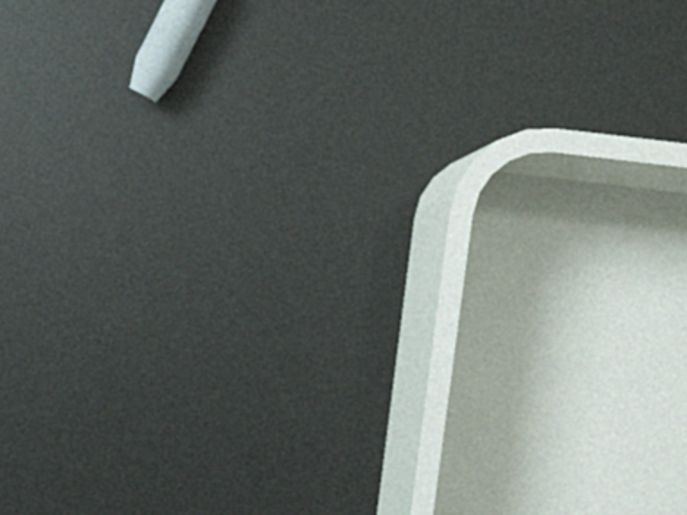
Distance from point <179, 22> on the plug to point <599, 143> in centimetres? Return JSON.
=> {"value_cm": 9.5}
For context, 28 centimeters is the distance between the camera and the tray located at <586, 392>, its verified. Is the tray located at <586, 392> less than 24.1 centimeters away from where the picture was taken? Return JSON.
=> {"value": false}
